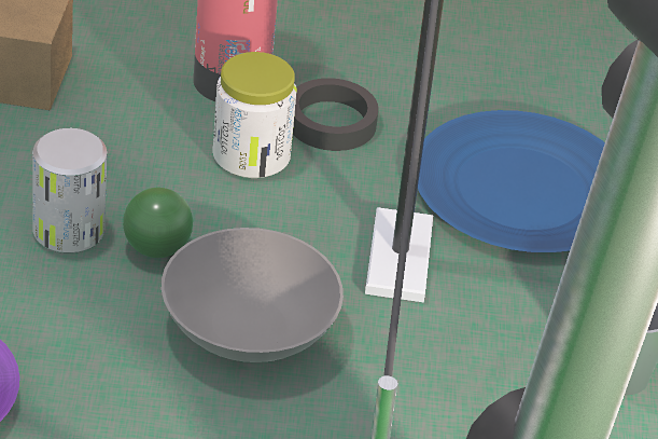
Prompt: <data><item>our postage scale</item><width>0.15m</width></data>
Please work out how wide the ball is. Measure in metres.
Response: 0.07

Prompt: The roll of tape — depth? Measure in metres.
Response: 2.29

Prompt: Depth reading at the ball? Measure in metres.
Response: 2.1

